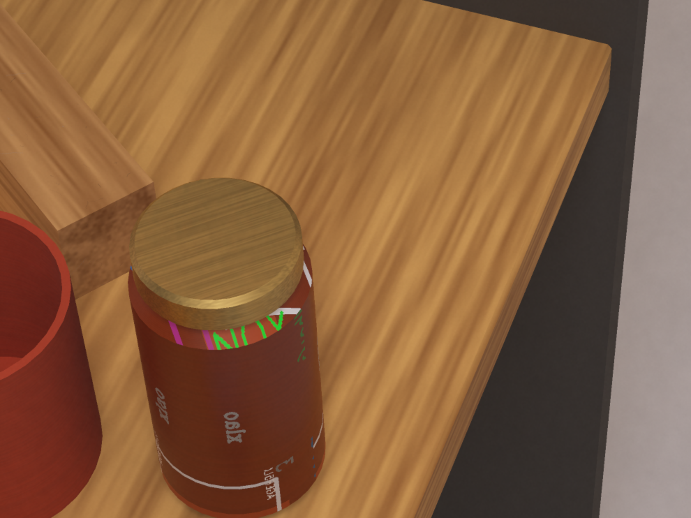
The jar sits 70 centimetres from the camera.
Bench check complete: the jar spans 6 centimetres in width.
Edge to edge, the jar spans 6 centimetres.
